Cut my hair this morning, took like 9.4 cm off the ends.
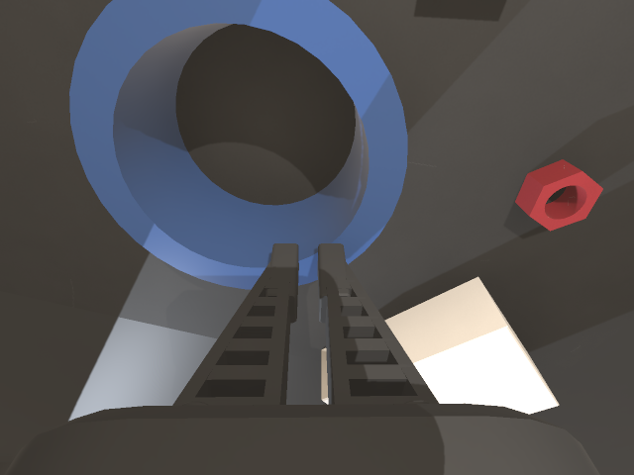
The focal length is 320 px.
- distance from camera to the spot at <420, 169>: 14.8 cm
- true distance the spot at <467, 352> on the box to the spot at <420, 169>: 9.6 cm
